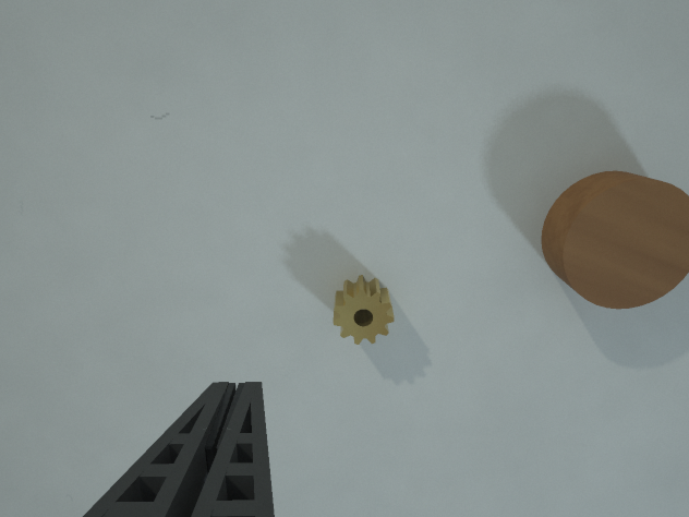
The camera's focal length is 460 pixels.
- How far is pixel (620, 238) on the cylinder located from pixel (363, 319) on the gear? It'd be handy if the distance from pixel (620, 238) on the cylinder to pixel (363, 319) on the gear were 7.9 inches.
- ~4.1 inches.
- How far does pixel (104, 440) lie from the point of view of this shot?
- ~9.2 inches.
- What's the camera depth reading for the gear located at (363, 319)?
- ~7.8 inches.
